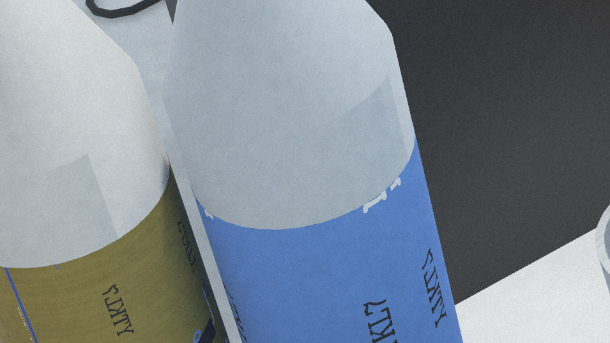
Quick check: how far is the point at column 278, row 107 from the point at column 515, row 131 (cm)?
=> My estimate is 19.5 cm.
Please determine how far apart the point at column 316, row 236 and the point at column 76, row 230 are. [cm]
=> Around 7.6 cm, point to point.
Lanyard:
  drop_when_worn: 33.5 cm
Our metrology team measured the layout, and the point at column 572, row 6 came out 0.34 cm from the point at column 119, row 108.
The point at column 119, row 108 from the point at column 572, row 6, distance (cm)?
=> Roughly 21.1 cm. The 0.34 cm figure must have the wrong number or unit.
